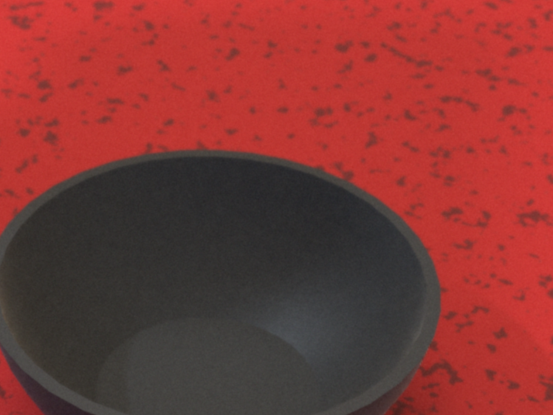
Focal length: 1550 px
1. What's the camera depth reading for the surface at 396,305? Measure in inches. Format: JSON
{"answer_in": 13.8}
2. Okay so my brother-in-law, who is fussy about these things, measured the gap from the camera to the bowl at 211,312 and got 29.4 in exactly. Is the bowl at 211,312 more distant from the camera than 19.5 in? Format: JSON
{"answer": true}
